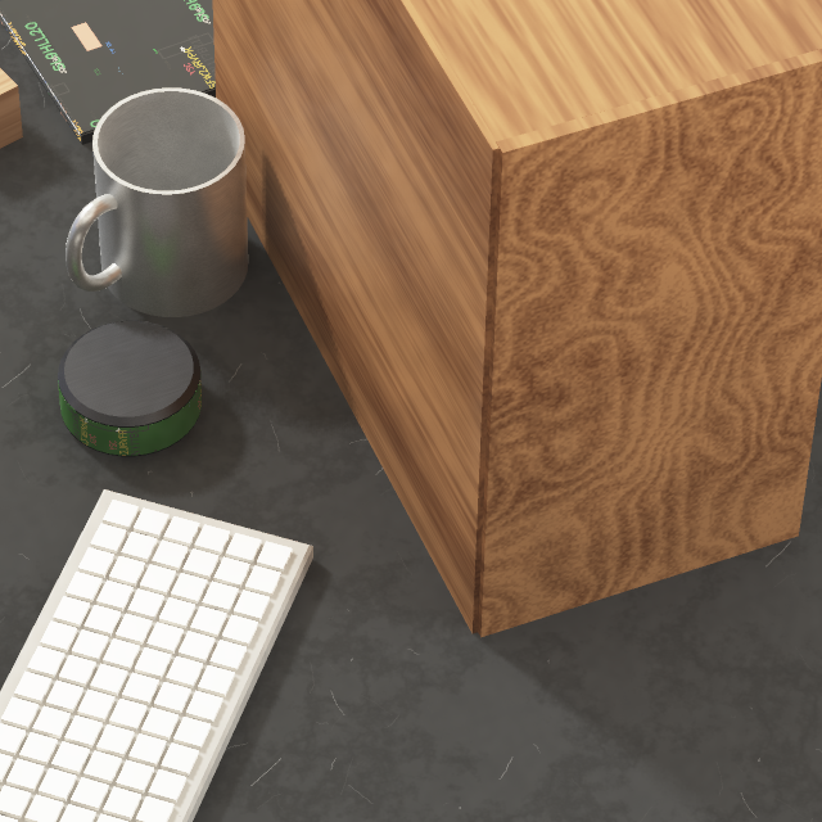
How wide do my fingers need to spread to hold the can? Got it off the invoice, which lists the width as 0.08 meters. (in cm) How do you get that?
Actual span ≈ 8.0 cm (as stated)
There's nothing to calculate: the width is 8.0 cm.
